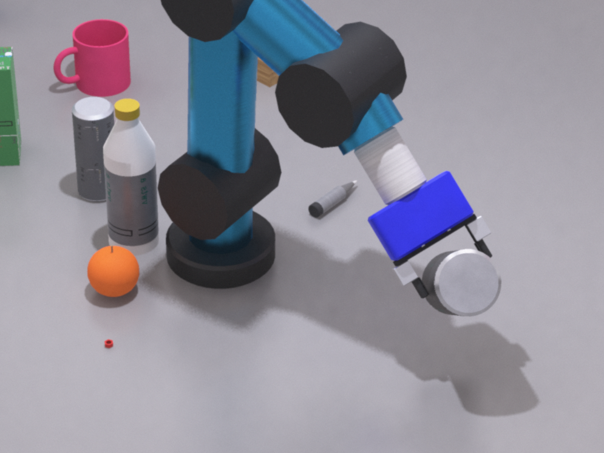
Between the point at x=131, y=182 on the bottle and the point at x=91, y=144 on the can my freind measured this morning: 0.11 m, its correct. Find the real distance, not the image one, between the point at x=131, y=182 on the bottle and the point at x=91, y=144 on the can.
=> 0.11 m
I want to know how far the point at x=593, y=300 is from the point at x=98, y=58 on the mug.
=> about 0.68 m
